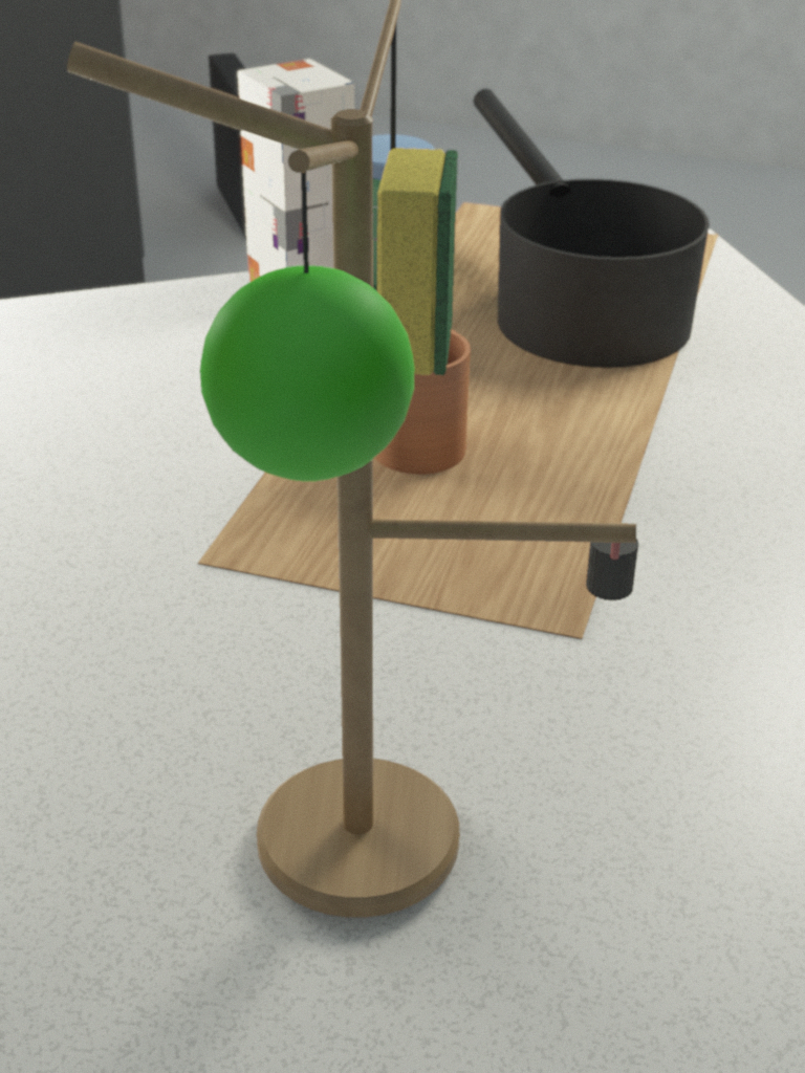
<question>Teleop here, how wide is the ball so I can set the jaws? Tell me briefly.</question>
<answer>I'd estimate 65 millimetres.</answer>
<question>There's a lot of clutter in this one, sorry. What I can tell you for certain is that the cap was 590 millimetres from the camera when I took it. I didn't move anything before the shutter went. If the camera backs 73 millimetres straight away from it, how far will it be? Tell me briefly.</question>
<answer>That comes to 663 millimetres.</answer>
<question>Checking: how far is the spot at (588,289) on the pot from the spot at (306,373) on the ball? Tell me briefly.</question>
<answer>690 millimetres</answer>
